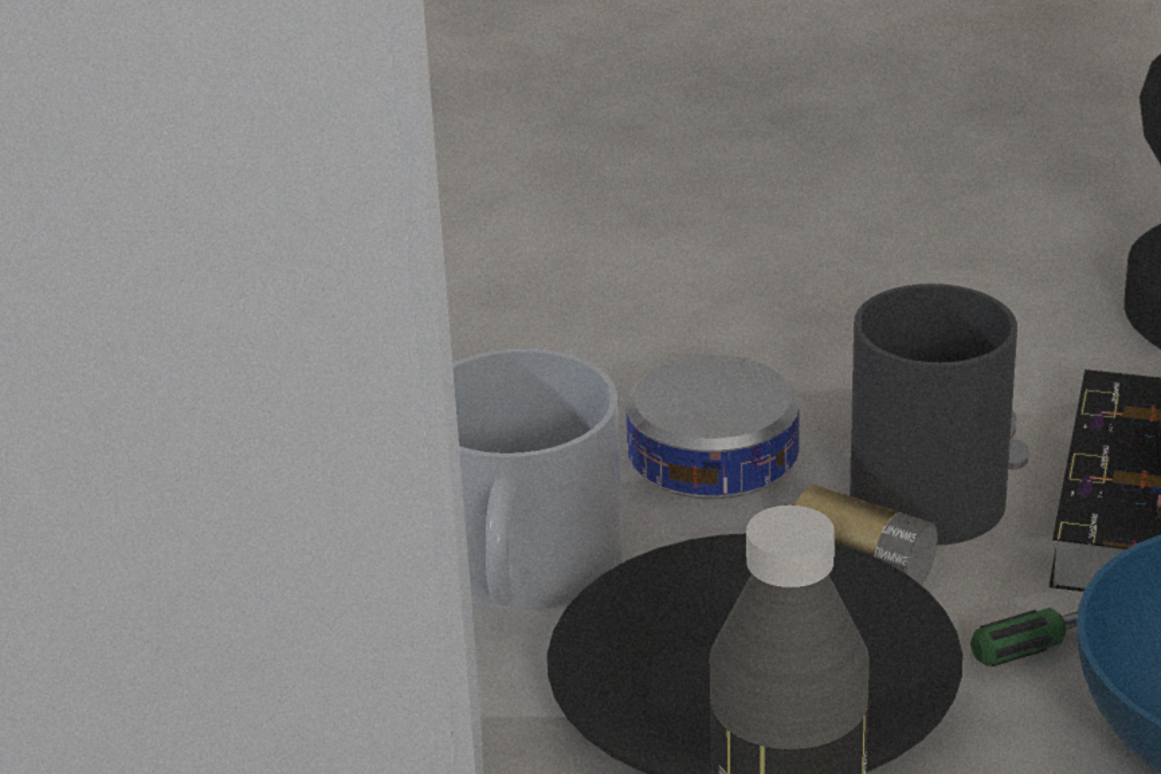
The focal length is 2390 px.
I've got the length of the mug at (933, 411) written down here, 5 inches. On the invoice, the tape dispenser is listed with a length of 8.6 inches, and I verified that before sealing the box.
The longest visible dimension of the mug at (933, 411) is 5 inches.
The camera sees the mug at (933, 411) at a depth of 48 inches.
